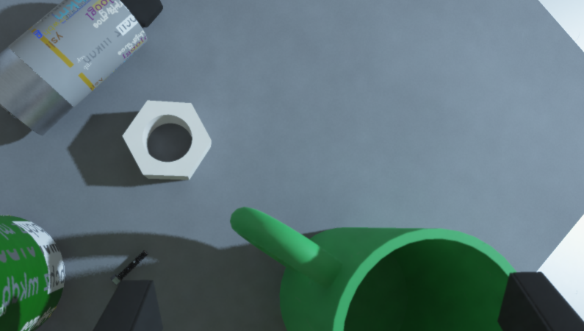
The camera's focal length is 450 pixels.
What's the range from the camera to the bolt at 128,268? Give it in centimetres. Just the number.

20

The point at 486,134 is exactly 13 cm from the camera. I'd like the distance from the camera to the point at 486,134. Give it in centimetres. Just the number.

13

